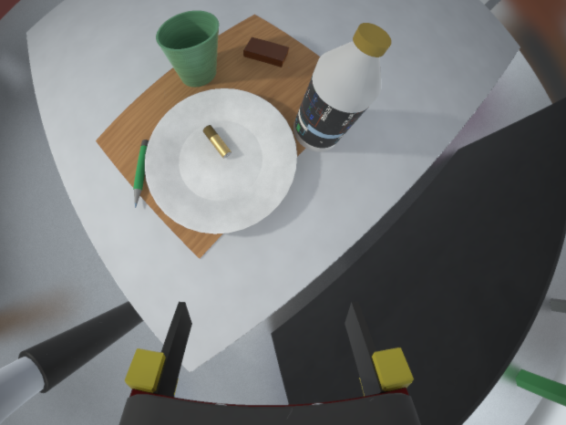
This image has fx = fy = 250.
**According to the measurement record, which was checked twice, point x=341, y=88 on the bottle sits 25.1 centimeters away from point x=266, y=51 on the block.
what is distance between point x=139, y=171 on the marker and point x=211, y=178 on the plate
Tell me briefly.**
Straight line: 12.2 centimeters.

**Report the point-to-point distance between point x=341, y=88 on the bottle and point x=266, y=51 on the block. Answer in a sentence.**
I get 25.1 centimeters.

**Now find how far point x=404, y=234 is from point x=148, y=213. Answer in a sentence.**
It comes to 117.8 centimeters.

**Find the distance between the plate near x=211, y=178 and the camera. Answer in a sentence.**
The camera is 37.4 centimeters from the plate near x=211, y=178.

